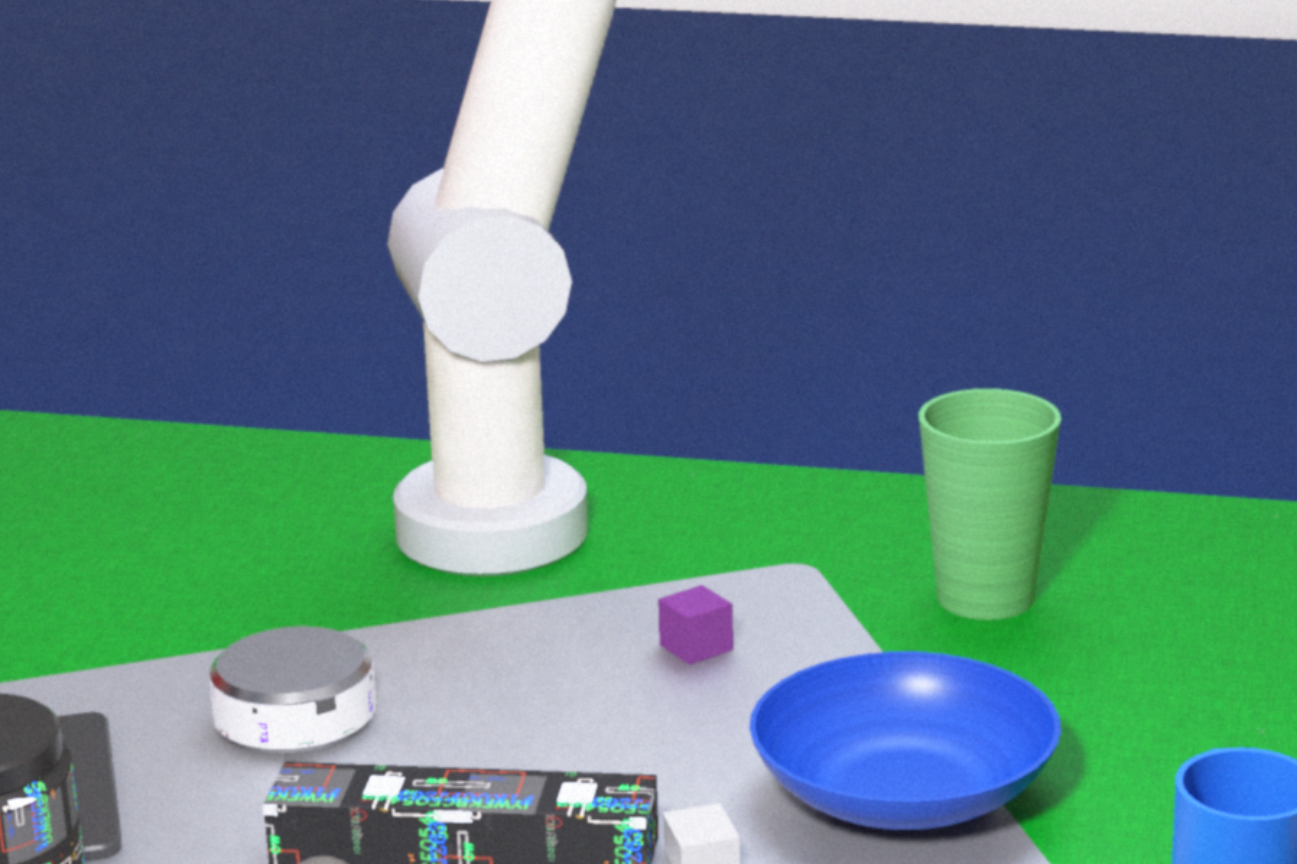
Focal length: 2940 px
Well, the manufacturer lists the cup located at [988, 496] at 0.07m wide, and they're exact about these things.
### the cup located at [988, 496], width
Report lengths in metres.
0.07

